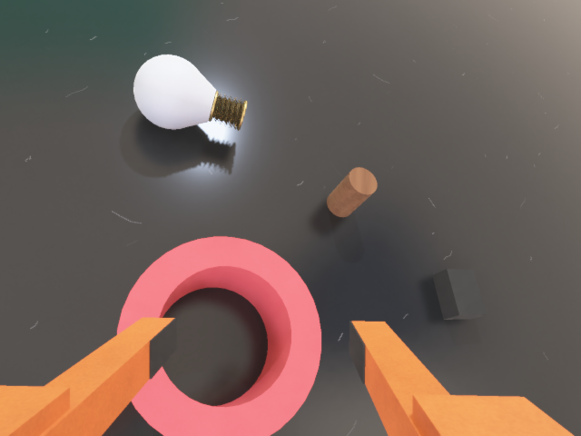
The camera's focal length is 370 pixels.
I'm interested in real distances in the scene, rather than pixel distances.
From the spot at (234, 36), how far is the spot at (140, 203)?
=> 8.5 inches.
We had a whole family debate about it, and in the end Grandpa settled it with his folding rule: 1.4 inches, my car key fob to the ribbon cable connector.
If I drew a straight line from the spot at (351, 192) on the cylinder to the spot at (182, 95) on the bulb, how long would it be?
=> 5.8 inches.
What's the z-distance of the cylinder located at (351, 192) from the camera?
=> 11.7 inches.
